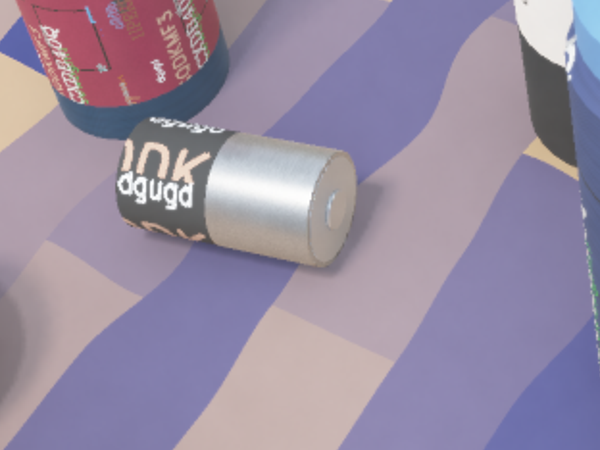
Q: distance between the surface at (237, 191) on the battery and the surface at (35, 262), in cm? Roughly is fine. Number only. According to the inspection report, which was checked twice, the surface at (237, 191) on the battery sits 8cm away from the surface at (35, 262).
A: 8
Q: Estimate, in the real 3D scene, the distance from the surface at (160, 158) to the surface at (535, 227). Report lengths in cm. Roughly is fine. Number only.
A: 11
